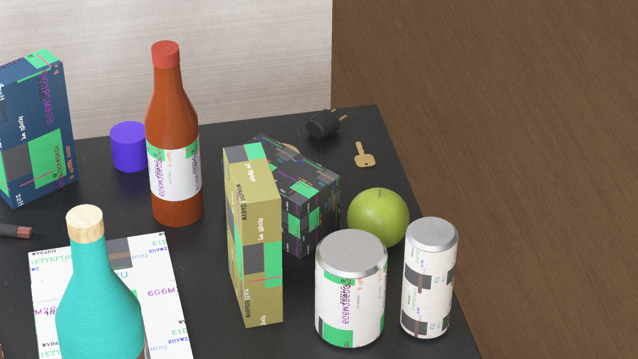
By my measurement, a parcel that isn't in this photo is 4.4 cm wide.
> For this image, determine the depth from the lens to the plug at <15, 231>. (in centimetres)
148.4
